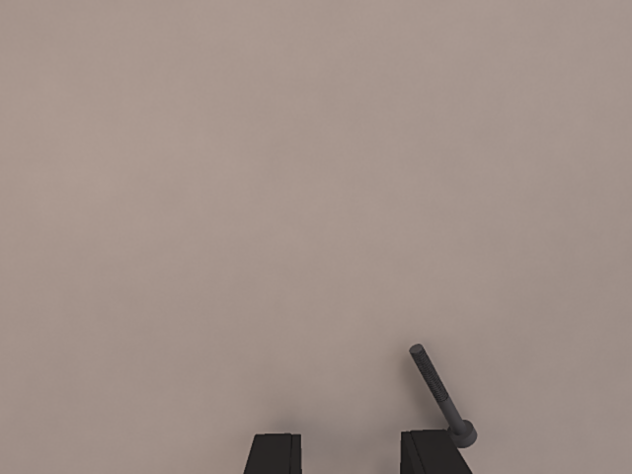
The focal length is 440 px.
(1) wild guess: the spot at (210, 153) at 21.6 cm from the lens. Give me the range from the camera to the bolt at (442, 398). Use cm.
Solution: 11.8 cm
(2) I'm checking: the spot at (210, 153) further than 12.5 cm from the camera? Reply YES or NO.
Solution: NO
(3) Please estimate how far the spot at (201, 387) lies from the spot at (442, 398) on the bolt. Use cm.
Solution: 6.5 cm
